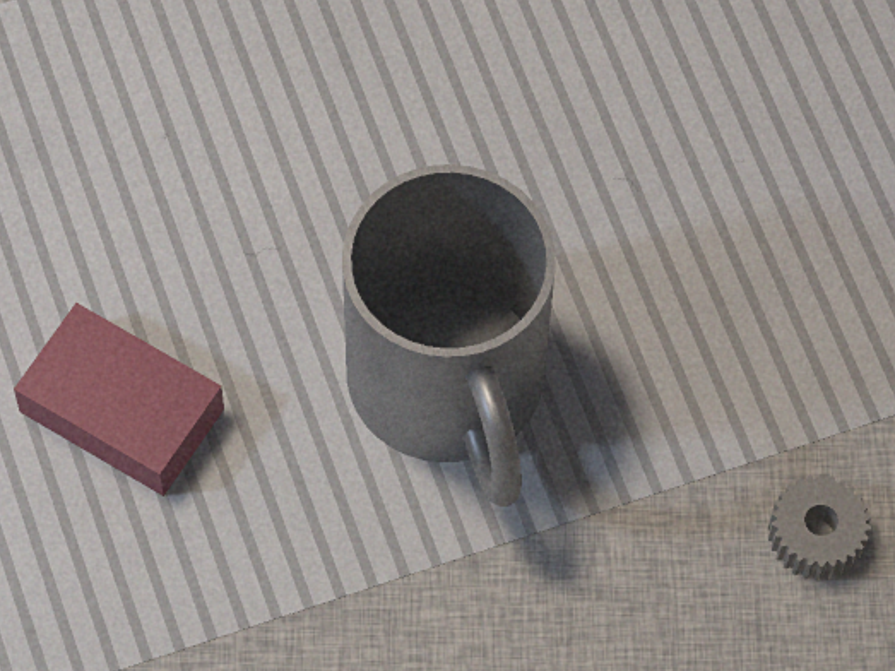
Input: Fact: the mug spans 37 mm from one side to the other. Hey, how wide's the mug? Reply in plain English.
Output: You said it's 37 mm.
